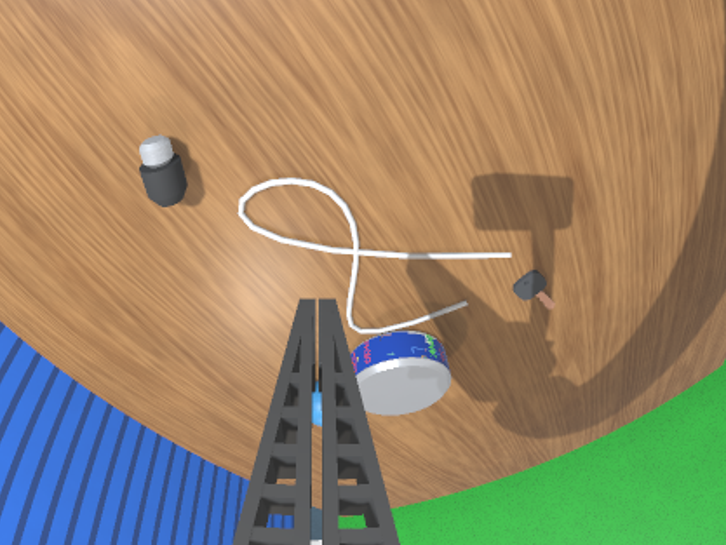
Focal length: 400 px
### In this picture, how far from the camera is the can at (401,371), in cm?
Looks like 29.2 centimetres.

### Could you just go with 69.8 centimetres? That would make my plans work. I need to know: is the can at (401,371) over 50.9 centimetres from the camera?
No

